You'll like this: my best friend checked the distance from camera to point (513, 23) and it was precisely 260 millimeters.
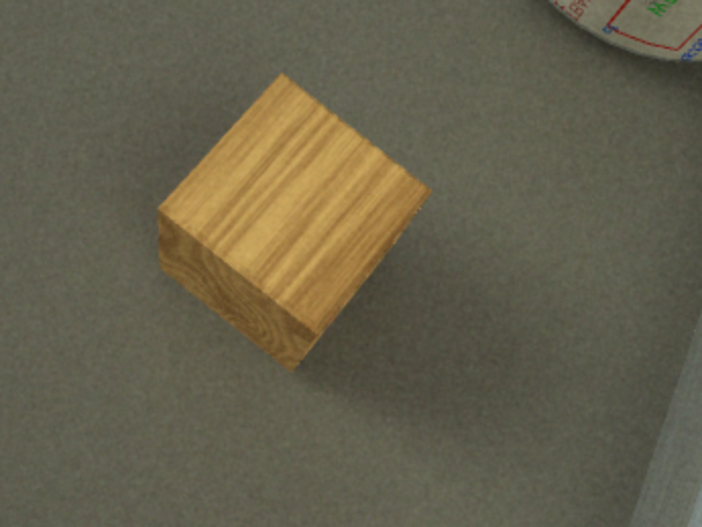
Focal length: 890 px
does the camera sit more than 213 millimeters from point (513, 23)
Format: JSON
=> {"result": true}
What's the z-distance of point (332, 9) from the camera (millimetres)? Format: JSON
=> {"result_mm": 250}
